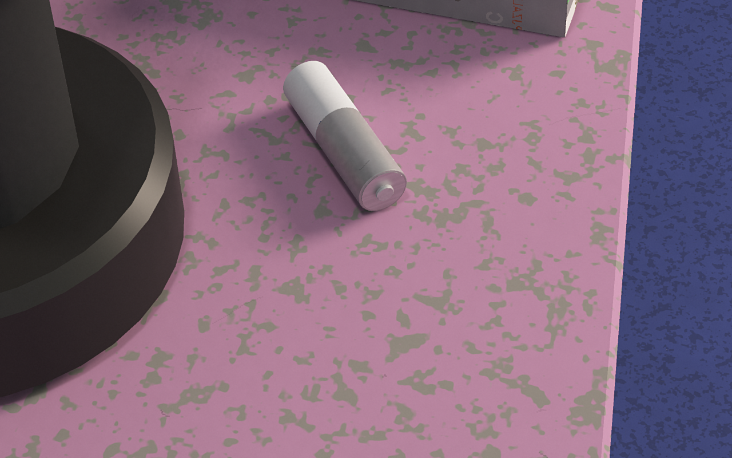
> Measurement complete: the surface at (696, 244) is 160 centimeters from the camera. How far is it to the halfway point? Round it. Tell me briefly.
It works out to 80 centimeters.
